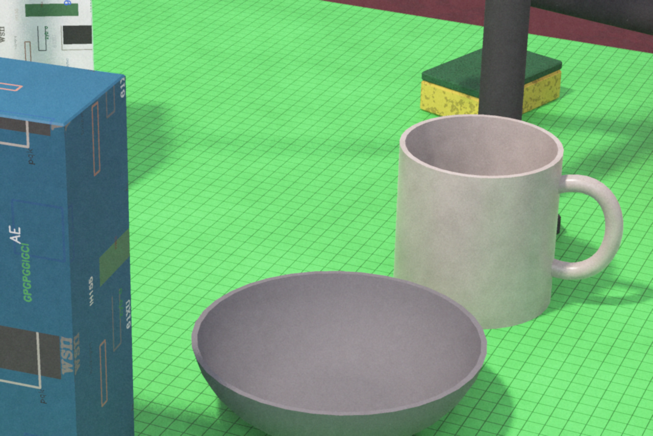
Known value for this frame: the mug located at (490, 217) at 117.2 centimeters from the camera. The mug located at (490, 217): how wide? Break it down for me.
Distance ≈ 117.2 cm (given)
Edge pixels: (396, 217), (622, 228)
Size in pixels = √((622 - 396)² + (228 - 217)²) = 226 px
Focal length ≈ 1800 px
Actual size = distance × size in pixels / focal length = 117.2 × 226 / 1800 = 14.7 cm
